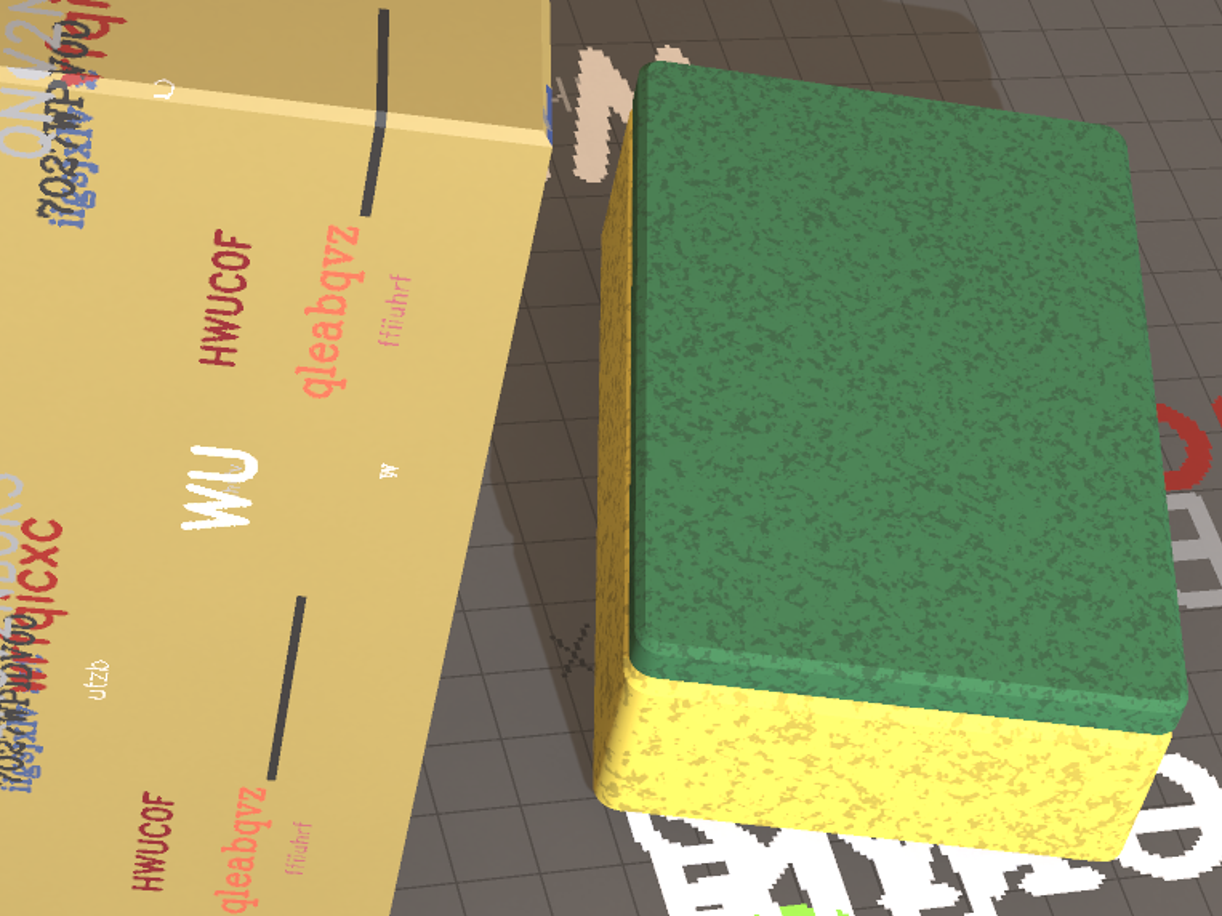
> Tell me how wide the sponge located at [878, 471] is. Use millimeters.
68
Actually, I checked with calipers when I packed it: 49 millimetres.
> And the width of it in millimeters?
49
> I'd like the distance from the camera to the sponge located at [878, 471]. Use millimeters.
327
